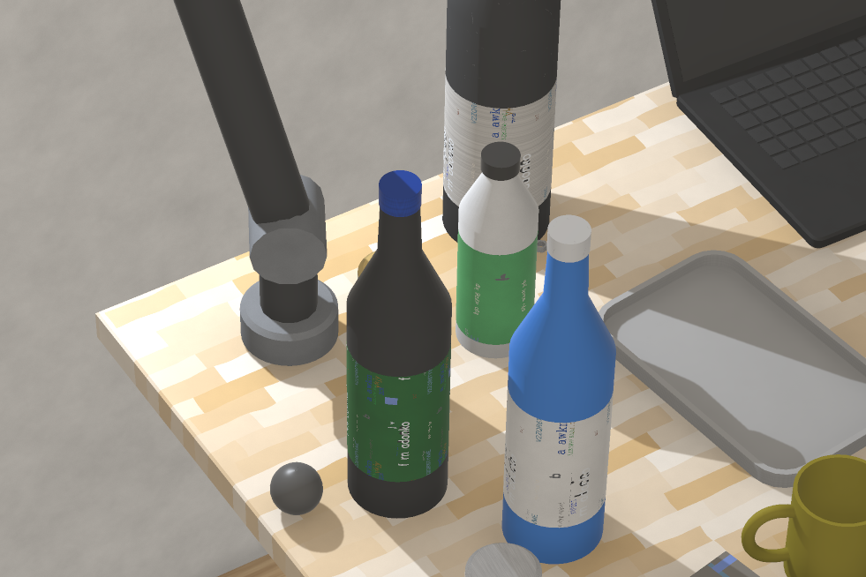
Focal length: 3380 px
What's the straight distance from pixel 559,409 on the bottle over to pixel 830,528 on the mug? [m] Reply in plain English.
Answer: I get 0.22 metres.
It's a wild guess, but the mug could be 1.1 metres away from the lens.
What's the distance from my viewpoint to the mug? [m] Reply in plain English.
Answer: About 2.43 metres.
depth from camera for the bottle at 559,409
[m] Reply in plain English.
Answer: Roughly 2.39 metres from the viewpoint.
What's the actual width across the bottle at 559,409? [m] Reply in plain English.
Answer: About 0.07 metres across.
